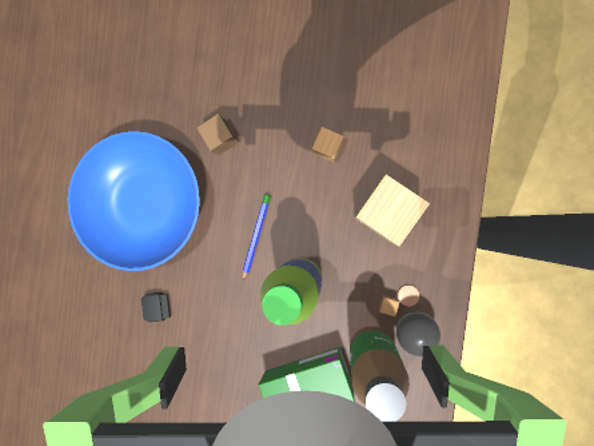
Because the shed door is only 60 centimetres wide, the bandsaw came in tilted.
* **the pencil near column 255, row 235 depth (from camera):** 40 centimetres.
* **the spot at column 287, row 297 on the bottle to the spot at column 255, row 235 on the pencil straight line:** 13.5 centimetres.
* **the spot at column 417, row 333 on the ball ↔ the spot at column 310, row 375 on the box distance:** 11.3 centimetres.
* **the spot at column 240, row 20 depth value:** 41 centimetres.
